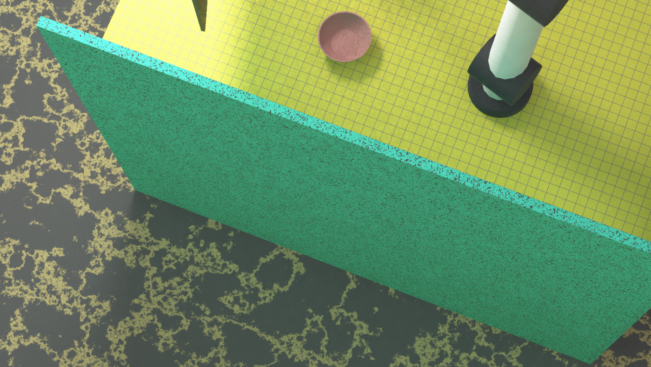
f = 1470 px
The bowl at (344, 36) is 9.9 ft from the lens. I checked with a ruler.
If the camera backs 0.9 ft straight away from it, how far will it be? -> 10.8 ft
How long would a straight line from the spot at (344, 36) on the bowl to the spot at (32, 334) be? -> 4.1 ft
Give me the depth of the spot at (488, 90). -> 9.6 ft
